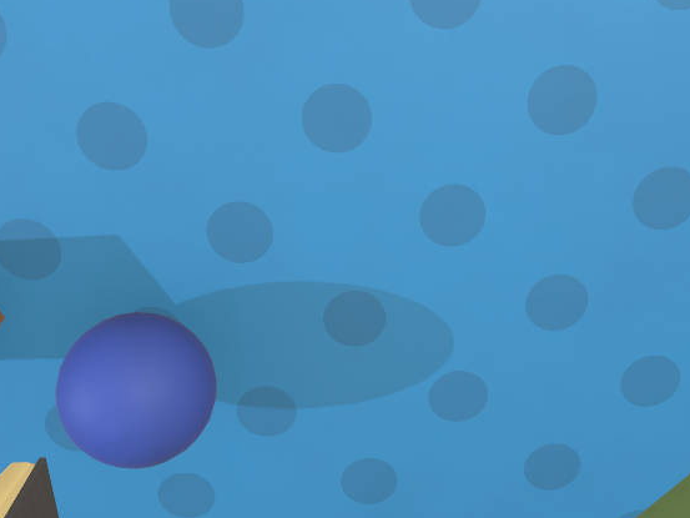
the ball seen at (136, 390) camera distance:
183 mm.
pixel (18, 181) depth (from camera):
200 mm.
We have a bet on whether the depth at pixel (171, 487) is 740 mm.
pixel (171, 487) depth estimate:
239 mm.
